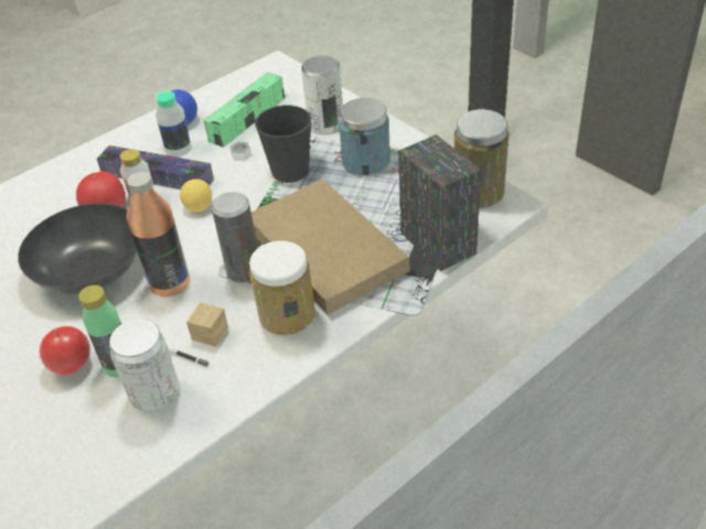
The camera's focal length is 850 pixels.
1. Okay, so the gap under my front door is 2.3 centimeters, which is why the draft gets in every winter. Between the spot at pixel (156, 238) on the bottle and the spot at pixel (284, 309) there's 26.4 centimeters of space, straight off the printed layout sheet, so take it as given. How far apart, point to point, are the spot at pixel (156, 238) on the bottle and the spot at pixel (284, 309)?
26.4 centimeters
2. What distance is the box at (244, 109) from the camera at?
194.8 centimeters
